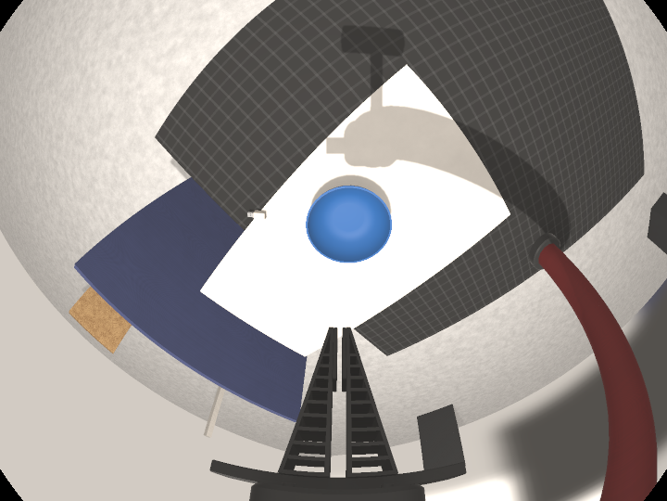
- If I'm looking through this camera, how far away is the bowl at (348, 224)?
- 422 millimeters
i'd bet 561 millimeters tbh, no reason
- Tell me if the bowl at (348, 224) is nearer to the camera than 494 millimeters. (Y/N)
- Y
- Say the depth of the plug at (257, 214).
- 408 millimeters
